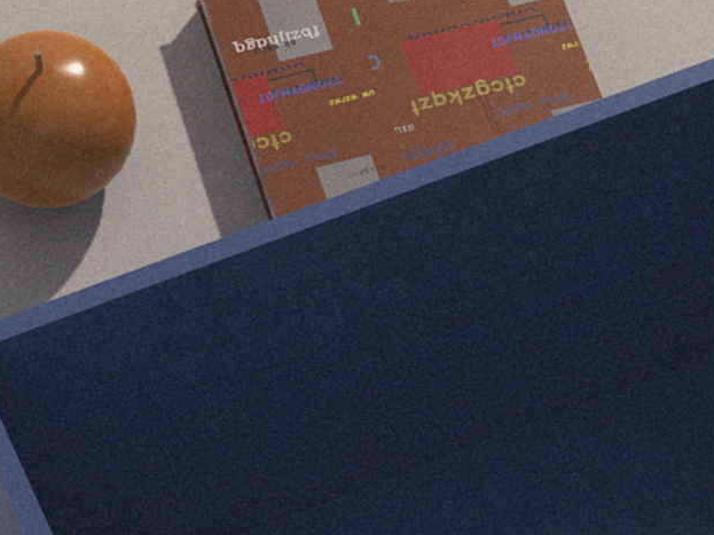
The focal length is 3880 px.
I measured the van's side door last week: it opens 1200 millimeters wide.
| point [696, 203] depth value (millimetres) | 1257 |
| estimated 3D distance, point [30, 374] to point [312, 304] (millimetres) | 94 |
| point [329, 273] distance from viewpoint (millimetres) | 1198 |
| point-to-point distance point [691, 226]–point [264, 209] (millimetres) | 183 |
